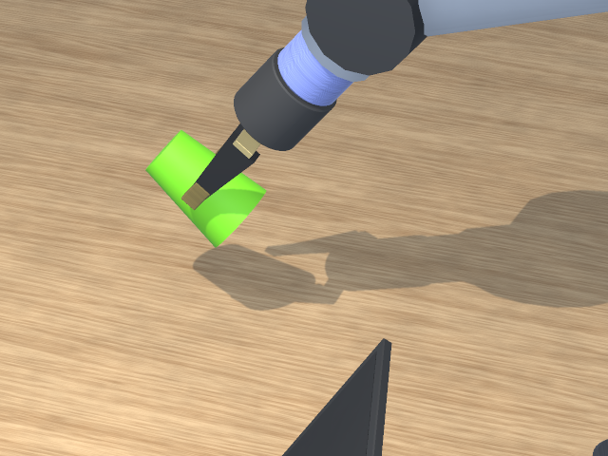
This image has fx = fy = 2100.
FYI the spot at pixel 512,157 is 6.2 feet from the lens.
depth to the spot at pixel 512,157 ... 6.2 feet.
